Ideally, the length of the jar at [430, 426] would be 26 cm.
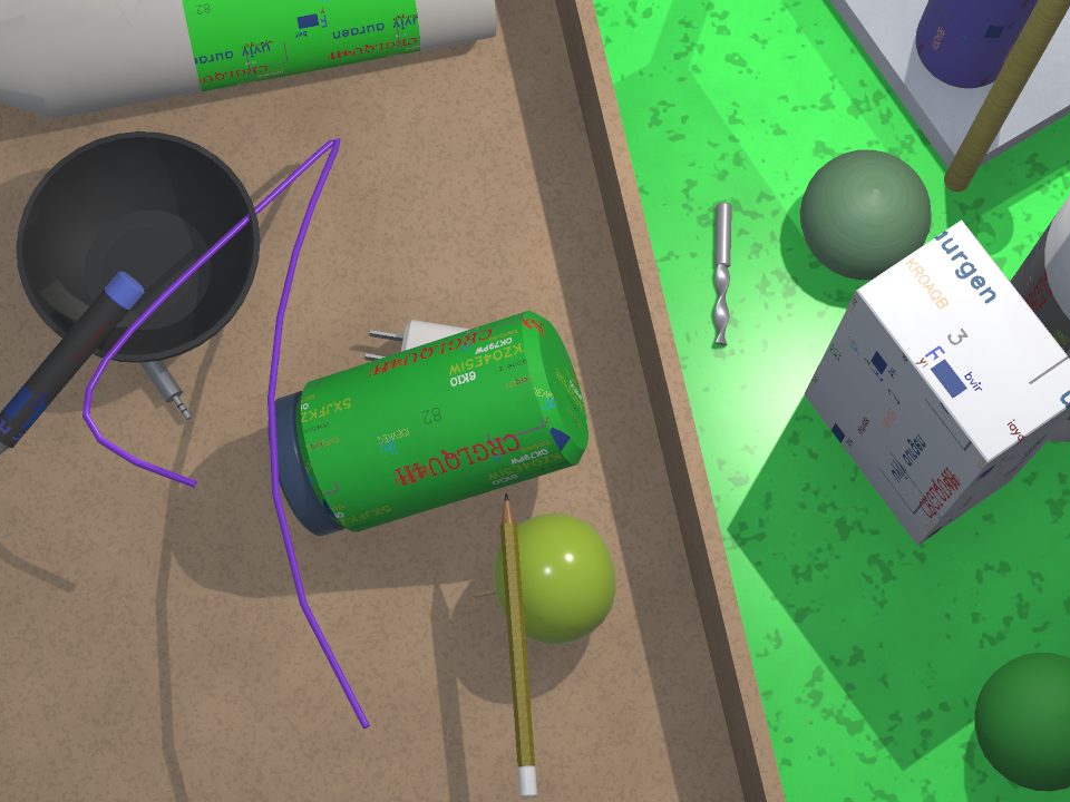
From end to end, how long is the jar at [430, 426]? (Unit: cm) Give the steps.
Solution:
Distance ≈ 117.8 cm
Edge pixels: (279, 471), (576, 380)
Span in the image = √((576 - 279)² + (471 - 380)²) = 311 px
Focal length ≈ 2440 px
Actual span = distance × span in the image / focal length = 117.8 × 311 / 2440 = 15.0 cm
